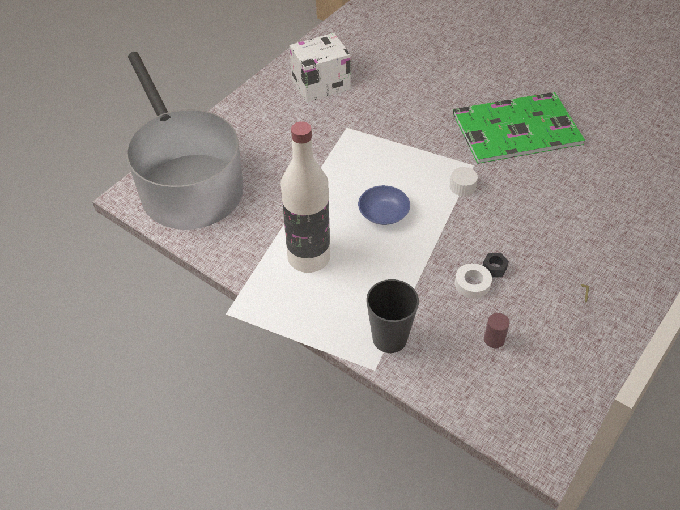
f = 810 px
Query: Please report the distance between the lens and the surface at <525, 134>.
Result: Close to 161 centimetres.
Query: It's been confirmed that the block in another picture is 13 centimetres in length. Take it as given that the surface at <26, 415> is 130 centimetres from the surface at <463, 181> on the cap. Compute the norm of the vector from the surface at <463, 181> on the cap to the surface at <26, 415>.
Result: Straight line: 130 centimetres.
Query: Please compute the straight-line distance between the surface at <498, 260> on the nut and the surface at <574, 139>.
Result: It comes to 35 centimetres.
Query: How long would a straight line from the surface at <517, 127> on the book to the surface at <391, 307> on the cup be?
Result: It comes to 52 centimetres.
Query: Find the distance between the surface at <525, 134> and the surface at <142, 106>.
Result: 164 centimetres
